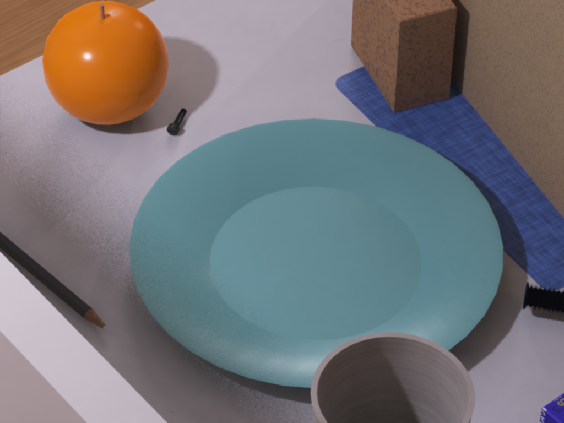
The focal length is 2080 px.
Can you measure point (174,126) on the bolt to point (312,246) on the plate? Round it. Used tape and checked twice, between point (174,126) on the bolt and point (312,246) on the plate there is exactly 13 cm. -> 13 cm
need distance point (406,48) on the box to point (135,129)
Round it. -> Roughly 18 cm
